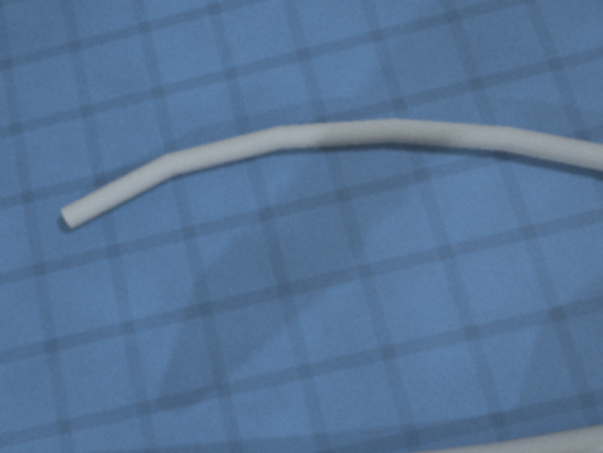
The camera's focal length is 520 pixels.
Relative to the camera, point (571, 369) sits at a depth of 13 cm.
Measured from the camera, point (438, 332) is 13 cm away.
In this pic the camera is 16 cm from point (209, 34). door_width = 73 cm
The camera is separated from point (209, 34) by 16 cm.
